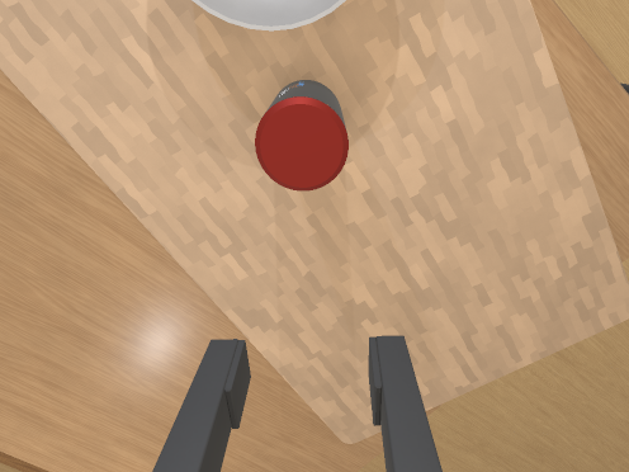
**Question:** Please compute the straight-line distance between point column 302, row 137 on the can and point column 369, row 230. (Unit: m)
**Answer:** 0.185 meters

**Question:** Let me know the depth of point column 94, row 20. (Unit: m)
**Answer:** 0.394 meters

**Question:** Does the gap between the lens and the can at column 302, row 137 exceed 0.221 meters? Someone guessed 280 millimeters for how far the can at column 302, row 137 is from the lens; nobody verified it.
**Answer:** yes

